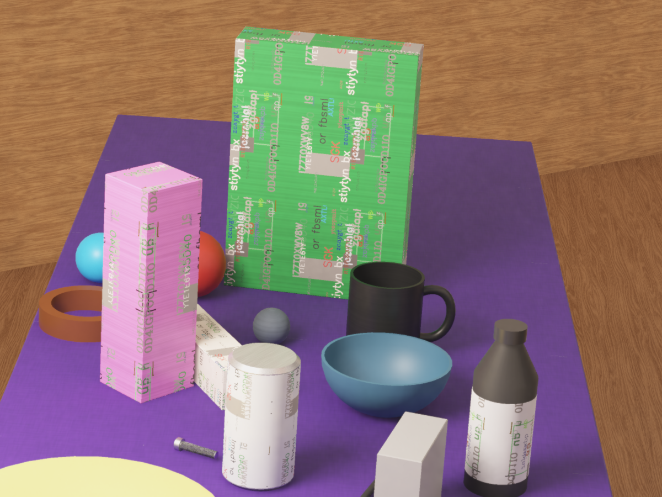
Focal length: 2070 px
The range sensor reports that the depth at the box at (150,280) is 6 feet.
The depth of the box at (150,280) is 6 feet.
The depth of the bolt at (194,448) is 5.8 feet.
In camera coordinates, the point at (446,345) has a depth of 6.7 feet.
